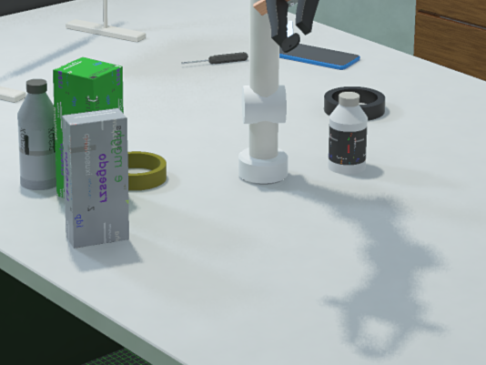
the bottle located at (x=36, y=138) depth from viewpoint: 234cm
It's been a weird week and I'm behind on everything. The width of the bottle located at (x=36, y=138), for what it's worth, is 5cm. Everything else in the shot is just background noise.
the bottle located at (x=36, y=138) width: 5cm
